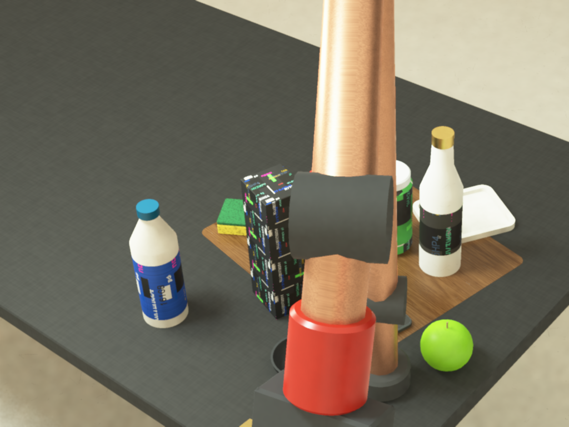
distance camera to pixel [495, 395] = 2469 mm
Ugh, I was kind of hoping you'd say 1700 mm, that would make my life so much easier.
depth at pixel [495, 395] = 2469 mm
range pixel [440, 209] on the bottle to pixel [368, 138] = 813 mm
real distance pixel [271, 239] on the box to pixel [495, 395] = 1081 mm
